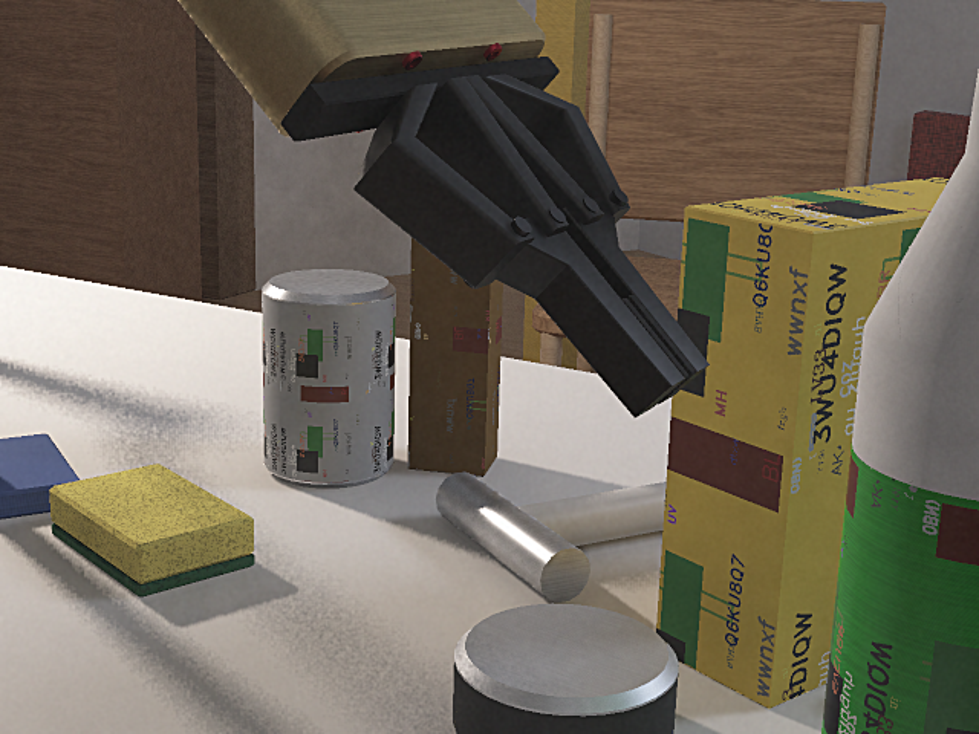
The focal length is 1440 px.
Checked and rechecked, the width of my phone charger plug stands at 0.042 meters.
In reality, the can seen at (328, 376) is 0.071 meters wide.
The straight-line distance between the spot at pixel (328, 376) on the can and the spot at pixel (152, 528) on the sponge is 0.145 meters.
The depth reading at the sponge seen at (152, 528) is 0.669 meters.
